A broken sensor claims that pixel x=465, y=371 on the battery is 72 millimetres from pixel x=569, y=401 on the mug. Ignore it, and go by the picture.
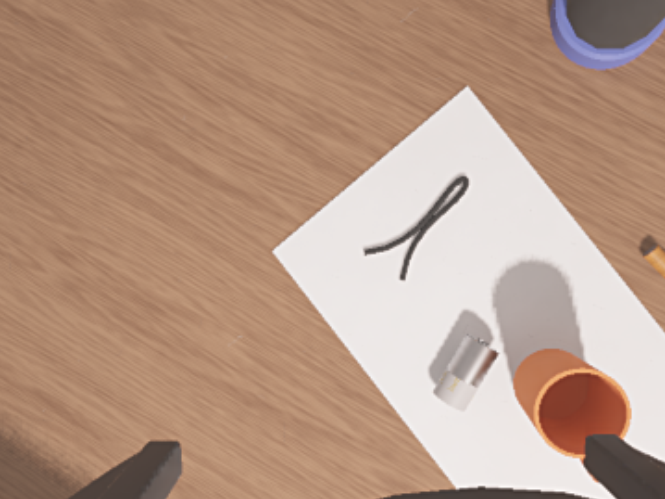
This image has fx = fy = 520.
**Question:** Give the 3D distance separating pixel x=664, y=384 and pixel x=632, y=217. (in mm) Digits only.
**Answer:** 148

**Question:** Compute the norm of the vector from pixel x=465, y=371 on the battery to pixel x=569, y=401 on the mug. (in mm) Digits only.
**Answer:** 102

